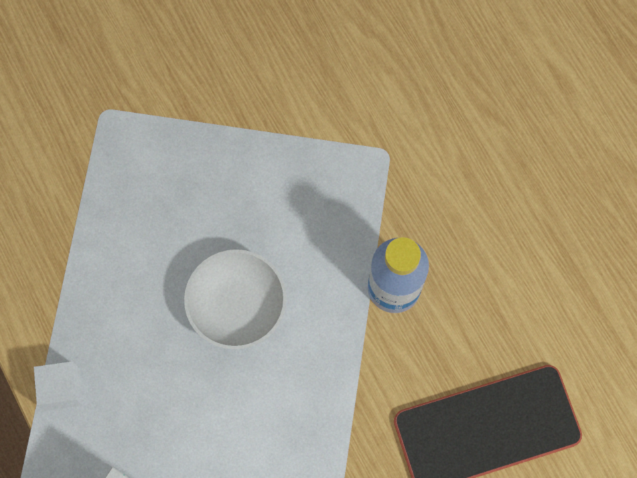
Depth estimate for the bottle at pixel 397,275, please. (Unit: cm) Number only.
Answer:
105.3
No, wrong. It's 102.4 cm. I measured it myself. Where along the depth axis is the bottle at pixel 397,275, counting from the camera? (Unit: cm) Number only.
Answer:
102.4
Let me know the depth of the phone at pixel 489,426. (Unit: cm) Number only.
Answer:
107.7
